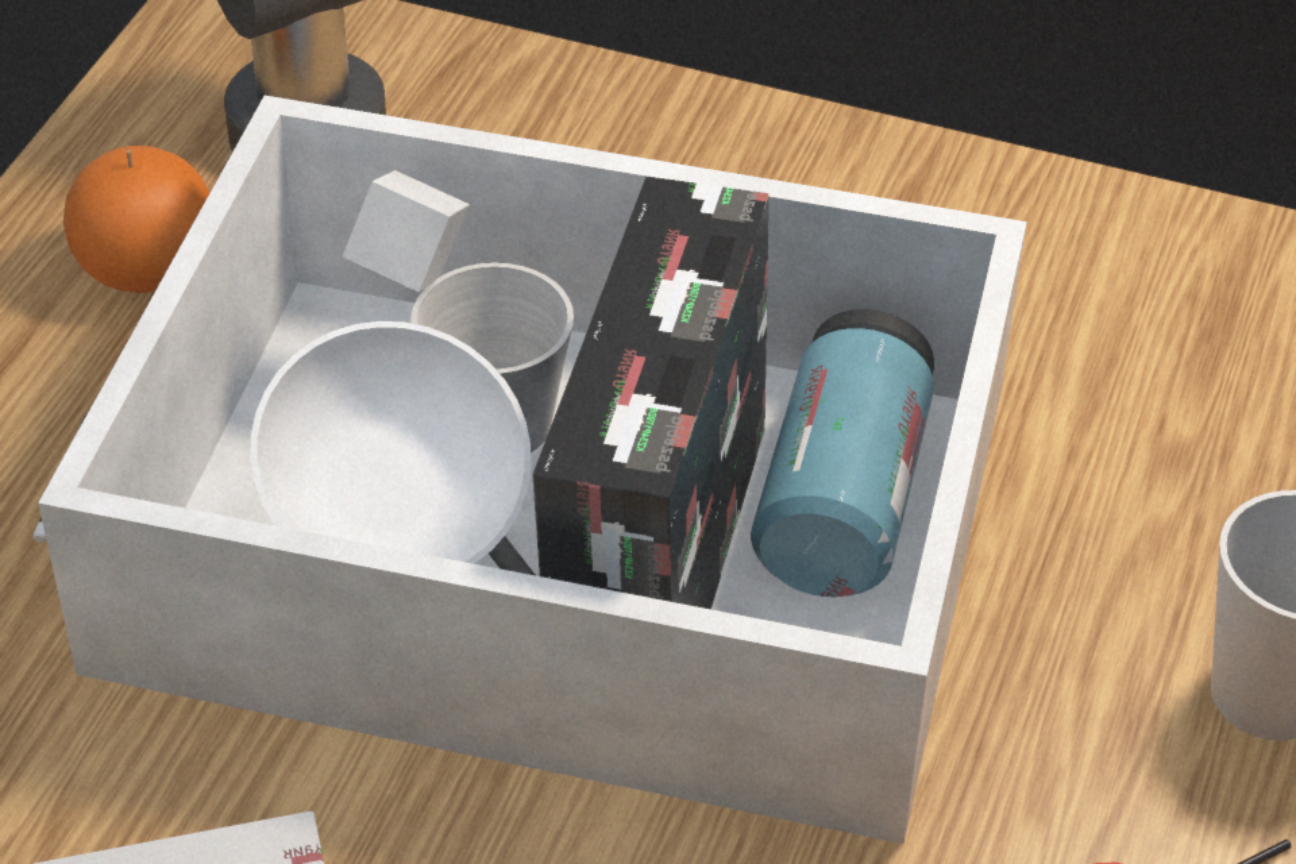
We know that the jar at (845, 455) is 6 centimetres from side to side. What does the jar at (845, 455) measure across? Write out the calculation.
True span ≈ 6.0 cm (given)
Answer: 6.0 cm
